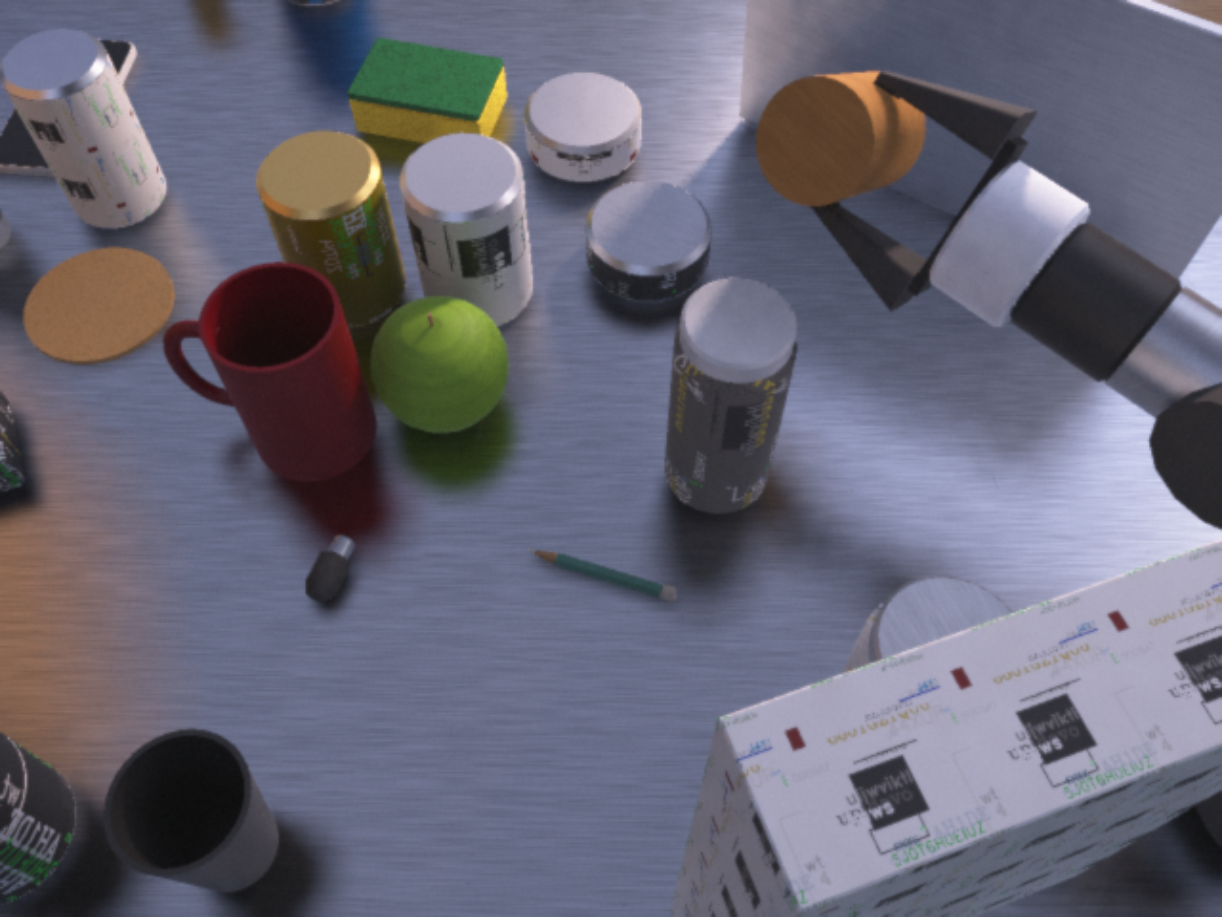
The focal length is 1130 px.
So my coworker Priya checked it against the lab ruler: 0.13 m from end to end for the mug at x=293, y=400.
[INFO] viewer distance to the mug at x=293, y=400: 0.62 m
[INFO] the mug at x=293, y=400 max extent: 0.13 m
